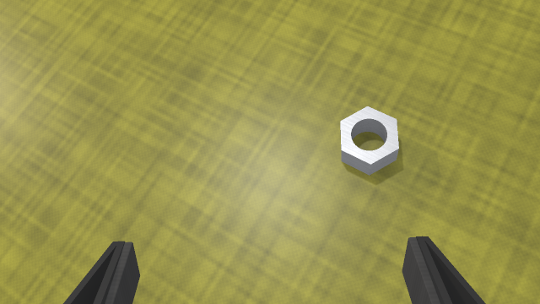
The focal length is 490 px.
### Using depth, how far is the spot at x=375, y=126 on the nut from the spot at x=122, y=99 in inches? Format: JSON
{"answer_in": 6.7}

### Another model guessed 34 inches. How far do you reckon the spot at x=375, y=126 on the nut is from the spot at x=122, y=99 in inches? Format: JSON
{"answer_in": 6.7}

